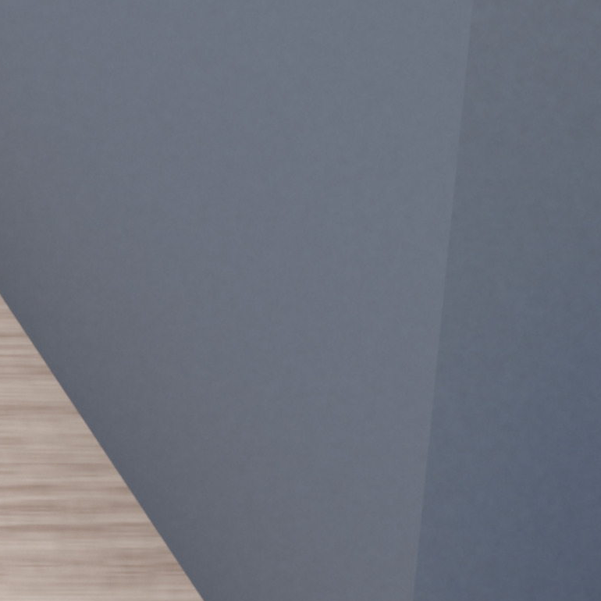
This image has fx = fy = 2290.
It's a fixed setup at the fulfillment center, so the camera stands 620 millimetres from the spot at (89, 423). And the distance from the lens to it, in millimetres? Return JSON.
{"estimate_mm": 620}
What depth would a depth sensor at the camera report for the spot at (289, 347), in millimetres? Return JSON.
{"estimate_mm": 474}
